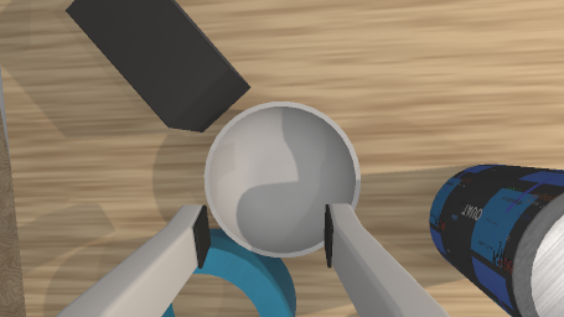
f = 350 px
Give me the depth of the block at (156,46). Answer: around 18.9 cm
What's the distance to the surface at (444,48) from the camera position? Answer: around 23.2 cm
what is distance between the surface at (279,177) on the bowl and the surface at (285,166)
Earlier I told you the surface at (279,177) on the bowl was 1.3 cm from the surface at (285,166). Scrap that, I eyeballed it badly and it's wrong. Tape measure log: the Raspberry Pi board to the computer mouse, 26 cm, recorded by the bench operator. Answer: around 0.9 cm
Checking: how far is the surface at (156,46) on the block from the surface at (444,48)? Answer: around 17.6 cm
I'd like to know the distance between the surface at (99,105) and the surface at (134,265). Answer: around 18.8 cm
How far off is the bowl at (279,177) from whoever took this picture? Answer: around 24.1 cm
